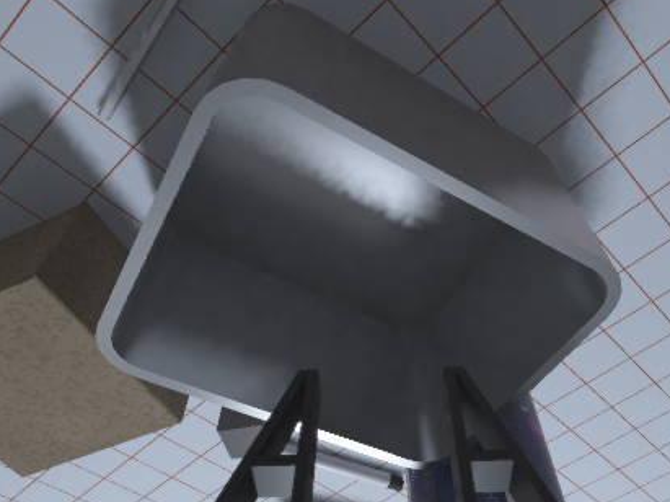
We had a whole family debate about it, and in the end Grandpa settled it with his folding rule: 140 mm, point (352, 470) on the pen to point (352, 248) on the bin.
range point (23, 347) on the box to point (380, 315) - 133 mm
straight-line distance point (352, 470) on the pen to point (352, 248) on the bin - 140 mm
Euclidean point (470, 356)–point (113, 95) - 154 mm
